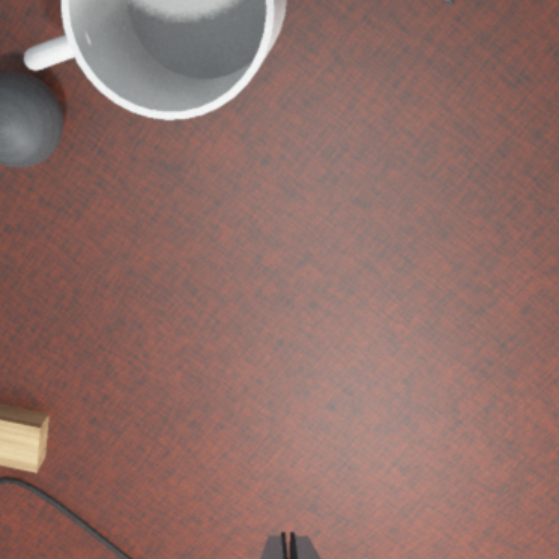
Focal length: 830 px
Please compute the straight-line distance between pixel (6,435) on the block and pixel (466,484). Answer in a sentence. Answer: Between pixel (6,435) on the block and pixel (466,484), the distance is 30.2 centimetres.
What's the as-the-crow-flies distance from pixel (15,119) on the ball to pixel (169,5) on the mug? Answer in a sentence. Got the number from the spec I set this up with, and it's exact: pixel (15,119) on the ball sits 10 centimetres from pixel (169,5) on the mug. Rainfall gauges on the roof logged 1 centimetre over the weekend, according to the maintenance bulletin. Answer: Taking depth into account, pixel (15,119) on the ball and pixel (169,5) on the mug are 10 centimetres apart.
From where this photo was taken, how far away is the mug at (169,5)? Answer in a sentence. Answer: The mug at (169,5) is at a depth of 43.6 centimetres.
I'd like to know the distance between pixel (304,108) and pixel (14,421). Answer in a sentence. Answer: A string stretched from pixel (304,108) to pixel (14,421) would measure 26.6 centimetres.
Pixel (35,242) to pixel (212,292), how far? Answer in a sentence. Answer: The Euclidean distance from pixel (35,242) to pixel (212,292) measures 11.1 centimetres.
